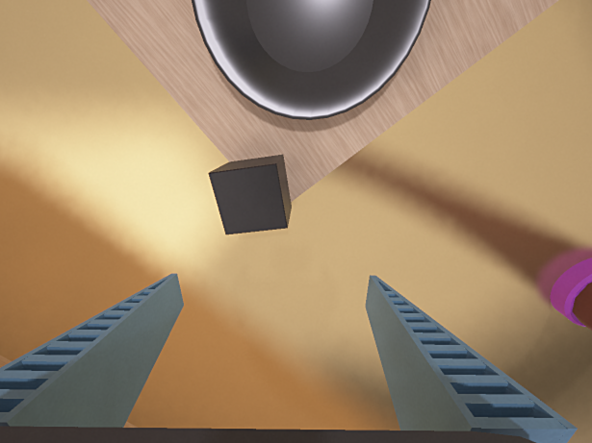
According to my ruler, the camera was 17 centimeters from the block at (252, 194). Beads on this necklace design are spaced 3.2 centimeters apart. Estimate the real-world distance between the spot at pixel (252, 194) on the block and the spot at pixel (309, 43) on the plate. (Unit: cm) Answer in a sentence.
The direct distance between the spot at pixel (252, 194) on the block and the spot at pixel (309, 43) on the plate works out to 11.7 centimeters.
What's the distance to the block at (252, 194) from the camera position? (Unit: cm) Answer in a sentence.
Along the camera's viewing axis, the block at (252, 194) is 17 centimeters out.
